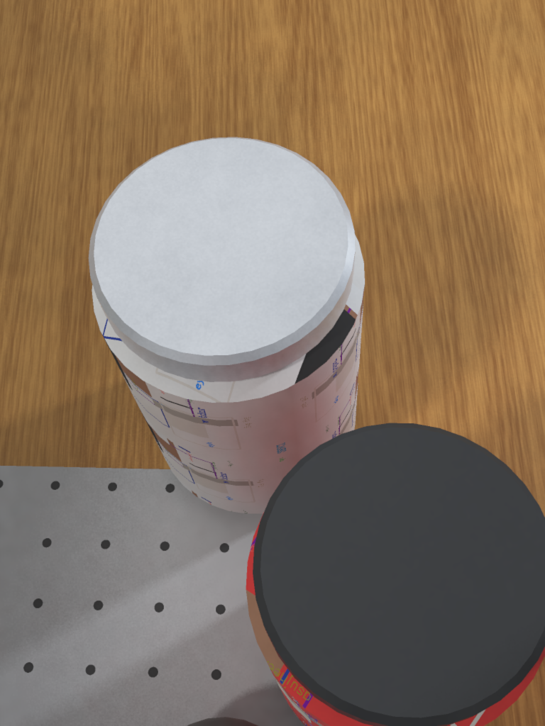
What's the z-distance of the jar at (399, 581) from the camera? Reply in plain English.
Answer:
The depth is 212 millimeters.
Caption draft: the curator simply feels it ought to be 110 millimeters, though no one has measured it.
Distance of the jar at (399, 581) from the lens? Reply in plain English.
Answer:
Estimated at 212 millimeters.
